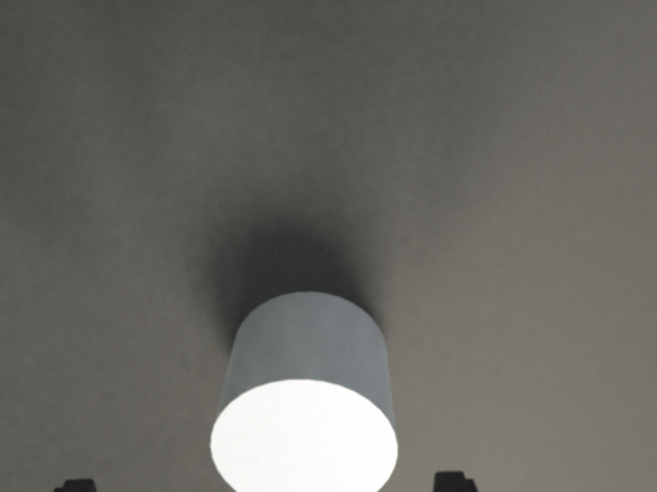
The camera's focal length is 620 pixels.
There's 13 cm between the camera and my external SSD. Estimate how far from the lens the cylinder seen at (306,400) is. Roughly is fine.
15 cm.
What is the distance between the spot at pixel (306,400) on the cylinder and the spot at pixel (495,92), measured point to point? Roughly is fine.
9 cm.
